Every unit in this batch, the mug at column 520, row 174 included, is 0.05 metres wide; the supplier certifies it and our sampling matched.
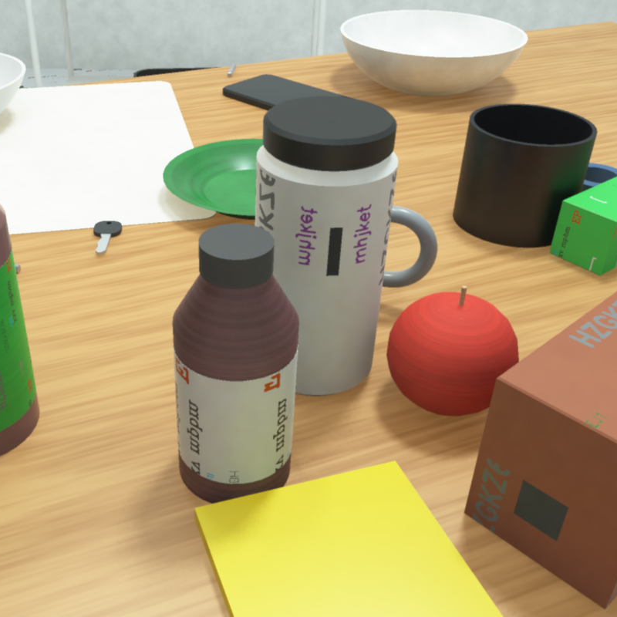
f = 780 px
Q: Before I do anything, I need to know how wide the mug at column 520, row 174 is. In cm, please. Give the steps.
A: Actual span = 5.0 cm (your figure)
No estimate is needed, so the answer is 5.0 cm.
